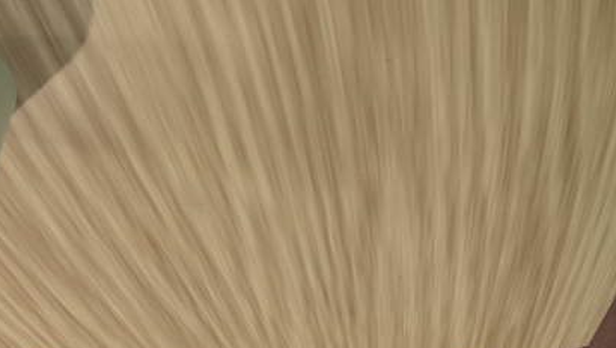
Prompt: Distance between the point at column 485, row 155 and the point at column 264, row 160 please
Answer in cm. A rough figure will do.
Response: 12 centimeters

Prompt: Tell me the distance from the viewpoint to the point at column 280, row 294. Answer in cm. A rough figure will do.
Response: 32 centimeters

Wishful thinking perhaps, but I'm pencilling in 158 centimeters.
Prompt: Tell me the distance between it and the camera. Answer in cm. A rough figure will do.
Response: 32 centimeters

